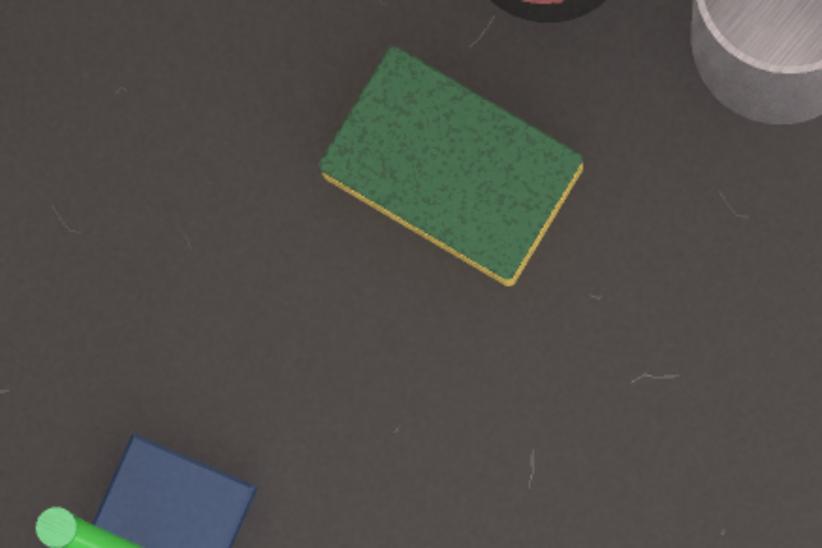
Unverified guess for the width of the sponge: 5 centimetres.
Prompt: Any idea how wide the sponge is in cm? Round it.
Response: 7 centimetres

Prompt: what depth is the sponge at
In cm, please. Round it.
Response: 169 centimetres

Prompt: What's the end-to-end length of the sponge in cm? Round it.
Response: 10 centimetres

